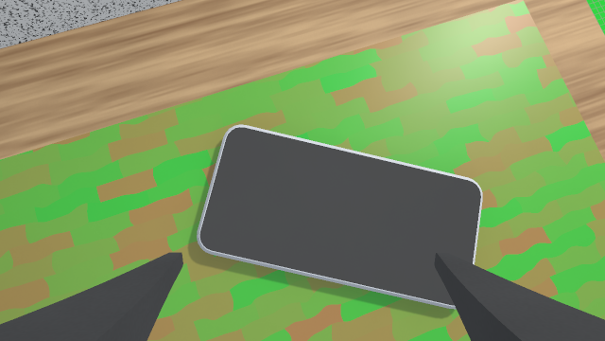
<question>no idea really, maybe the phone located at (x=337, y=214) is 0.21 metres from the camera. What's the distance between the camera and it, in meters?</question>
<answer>0.185</answer>
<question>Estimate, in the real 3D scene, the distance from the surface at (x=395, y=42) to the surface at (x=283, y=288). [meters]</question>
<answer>0.158</answer>
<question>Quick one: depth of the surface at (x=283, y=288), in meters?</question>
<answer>0.185</answer>
